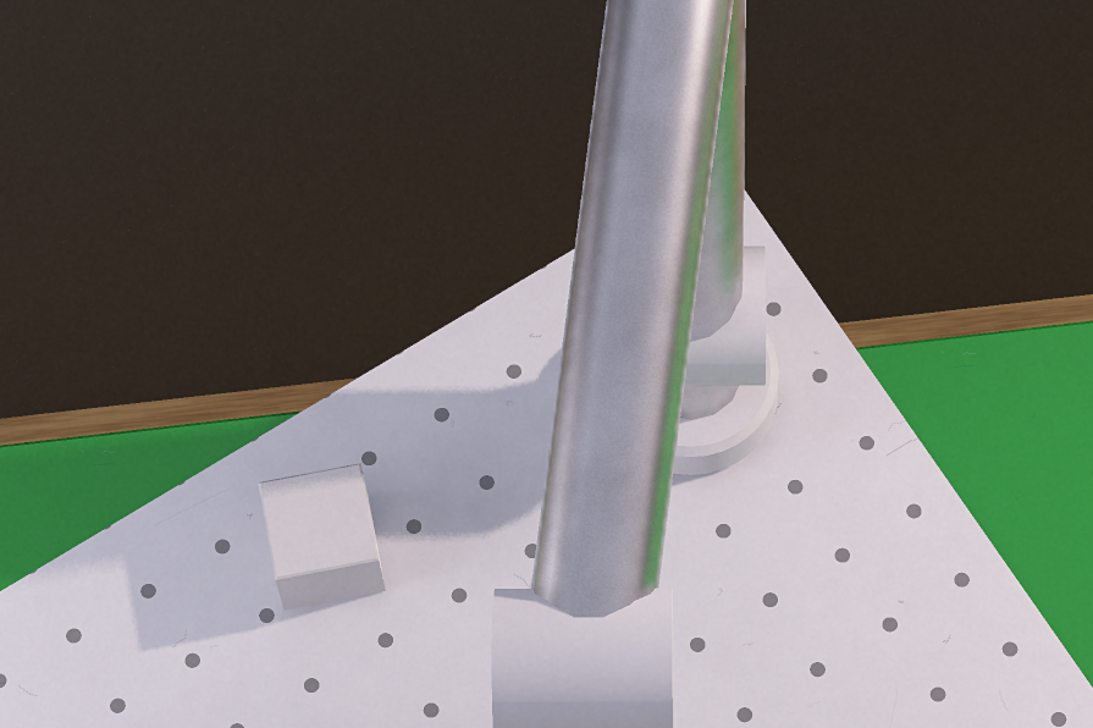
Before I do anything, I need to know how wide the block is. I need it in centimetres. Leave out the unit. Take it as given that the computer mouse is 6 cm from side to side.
5
